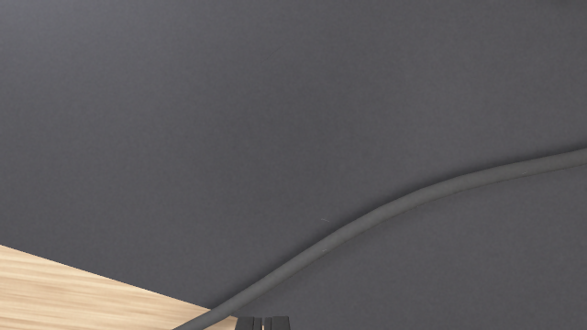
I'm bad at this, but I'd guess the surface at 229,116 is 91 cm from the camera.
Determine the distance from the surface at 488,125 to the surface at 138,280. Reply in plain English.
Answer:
Around 16.1 cm.
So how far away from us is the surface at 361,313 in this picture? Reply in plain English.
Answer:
It's roughly 19.5 cm from the lens.
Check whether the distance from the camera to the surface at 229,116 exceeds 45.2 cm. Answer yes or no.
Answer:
no
